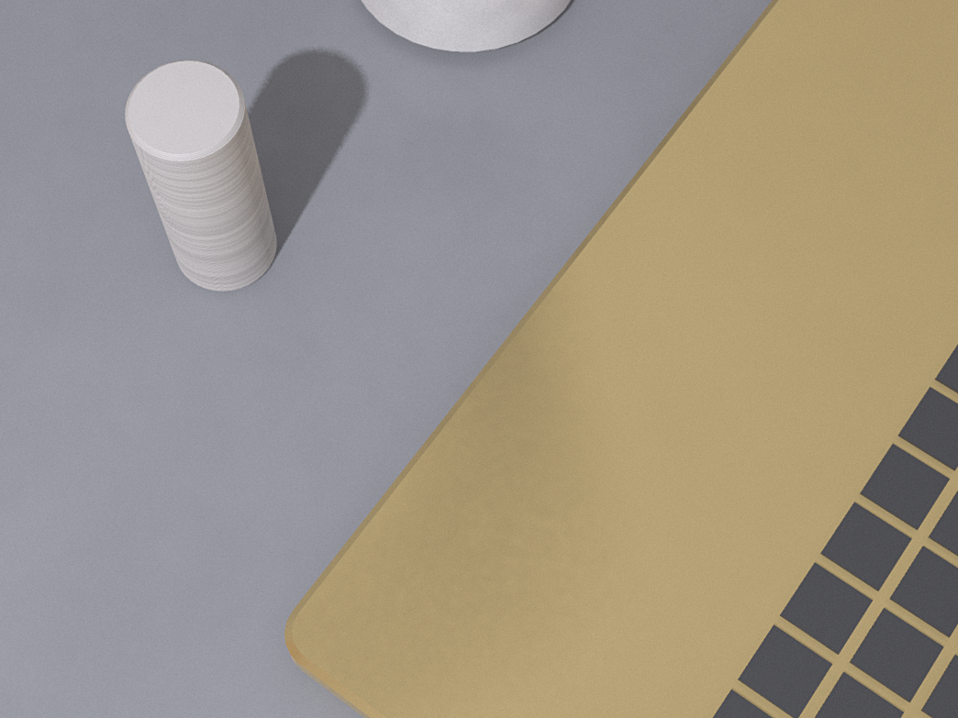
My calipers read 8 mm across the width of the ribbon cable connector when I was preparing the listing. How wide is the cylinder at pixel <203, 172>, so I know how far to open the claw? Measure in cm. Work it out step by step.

Distance: about 36.1 cm
Edges: (152, 193), (257, 158)
Apparent size = sqrt((257 - 152)^2 + (193 - 158)^2) = 111 px
Focal length: about 1480 px
True size = distance * apparent size / focal length = 36.1 * 111 / 1480 = 2.7 cm
